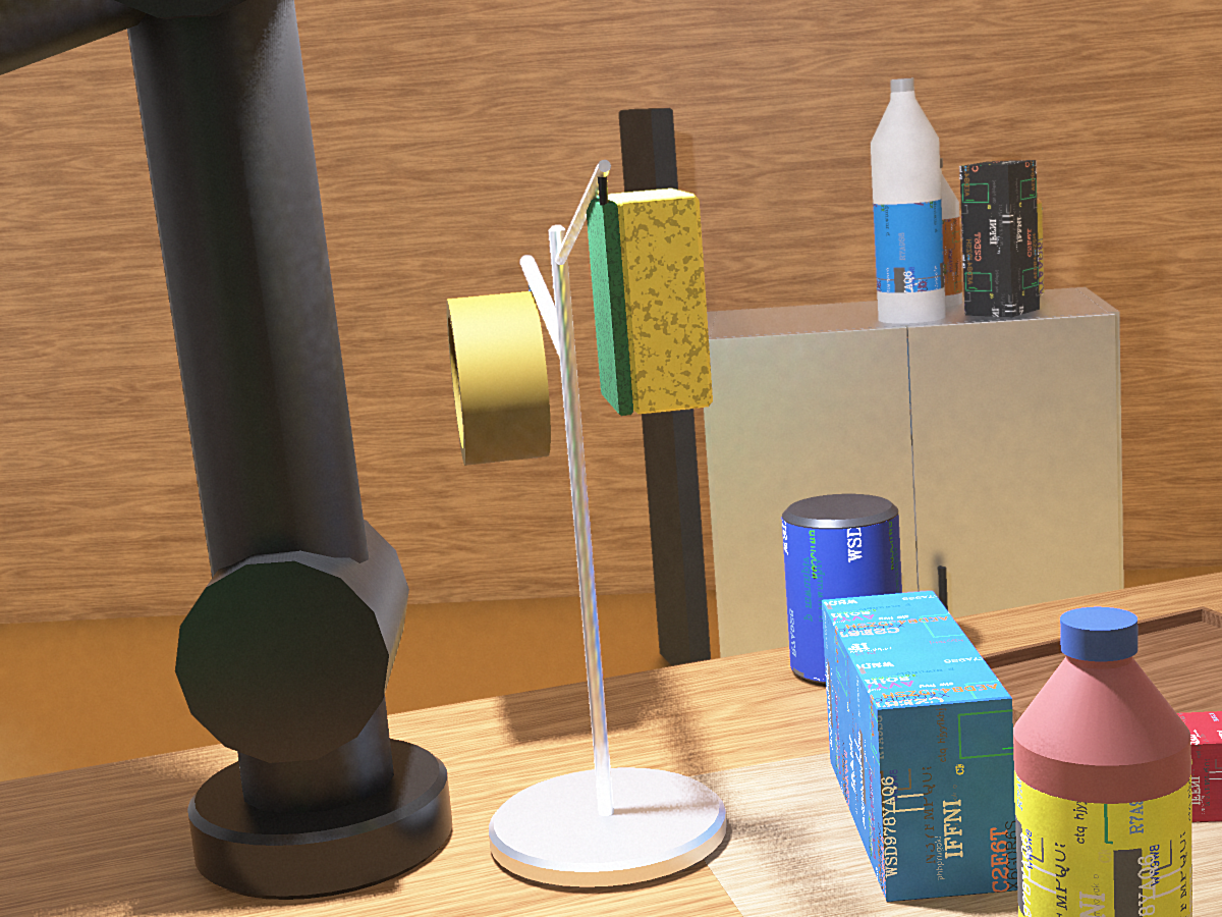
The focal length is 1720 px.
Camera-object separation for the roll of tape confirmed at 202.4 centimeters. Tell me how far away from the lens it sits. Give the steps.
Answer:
Depth ≈ 202.4 cm (your figure)
No estimate is needed, so the answer is 202.4 cm.
